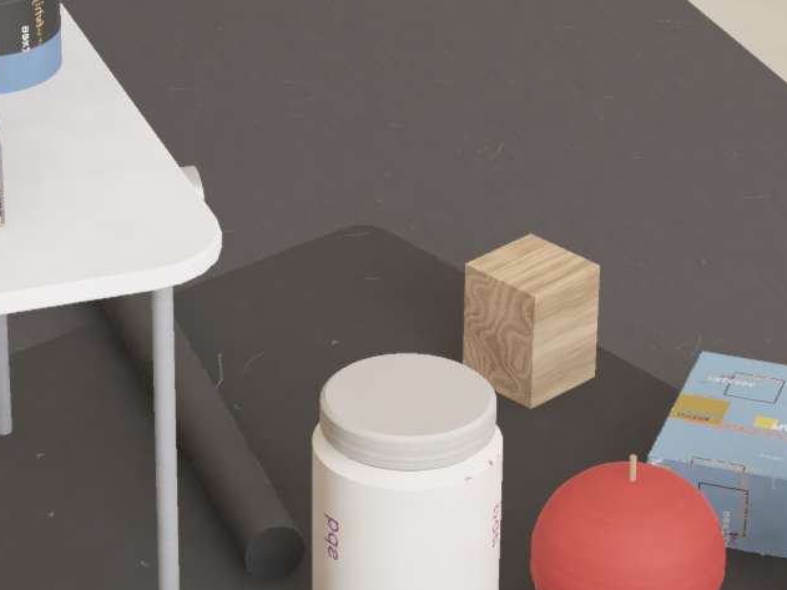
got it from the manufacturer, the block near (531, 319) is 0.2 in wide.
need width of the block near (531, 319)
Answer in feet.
I think there's been a mix-up: it looks like 0.2 feet, not 0.2 in.
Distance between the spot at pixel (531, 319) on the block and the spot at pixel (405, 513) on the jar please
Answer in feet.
0.7 feet
